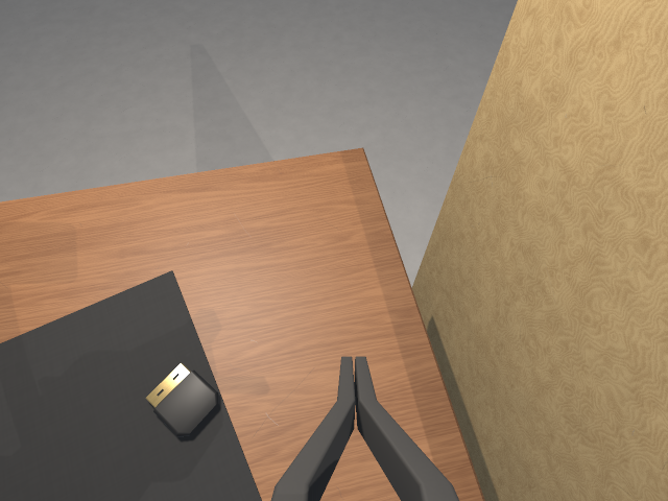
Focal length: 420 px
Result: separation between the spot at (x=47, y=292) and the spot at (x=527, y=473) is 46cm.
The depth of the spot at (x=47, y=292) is 30.5cm.
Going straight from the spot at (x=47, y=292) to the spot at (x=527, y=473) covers 46cm.
